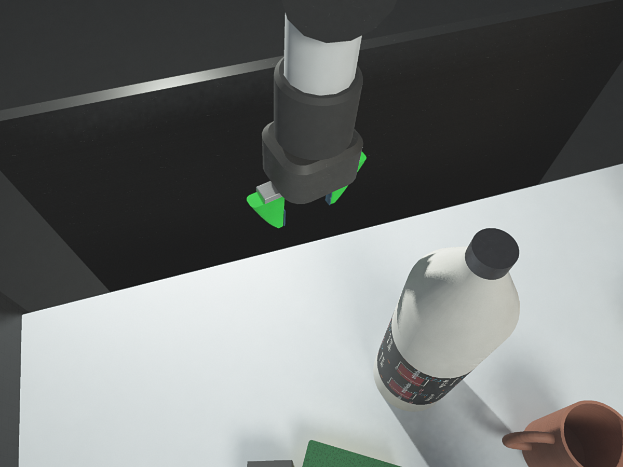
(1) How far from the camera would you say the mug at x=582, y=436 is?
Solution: About 52.1cm.
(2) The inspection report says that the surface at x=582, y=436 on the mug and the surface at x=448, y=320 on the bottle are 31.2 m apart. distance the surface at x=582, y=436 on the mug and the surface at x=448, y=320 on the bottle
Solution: I think there's been a mix-up: it looks like 31.2cm, not 31.2 m.
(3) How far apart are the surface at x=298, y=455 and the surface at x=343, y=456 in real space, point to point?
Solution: About 6.2cm.
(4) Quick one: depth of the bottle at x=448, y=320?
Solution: About 34.1cm.
